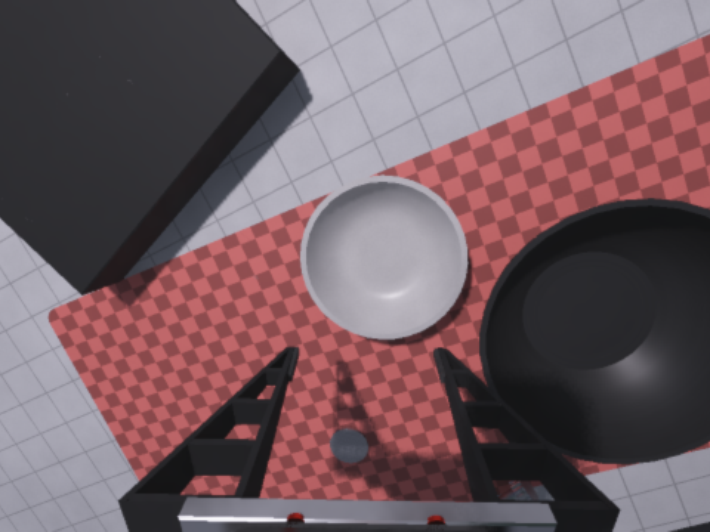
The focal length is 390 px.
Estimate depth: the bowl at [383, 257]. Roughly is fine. 8 inches
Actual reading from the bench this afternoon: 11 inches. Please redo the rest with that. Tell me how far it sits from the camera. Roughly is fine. 11 inches
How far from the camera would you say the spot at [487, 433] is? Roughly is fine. 12 inches
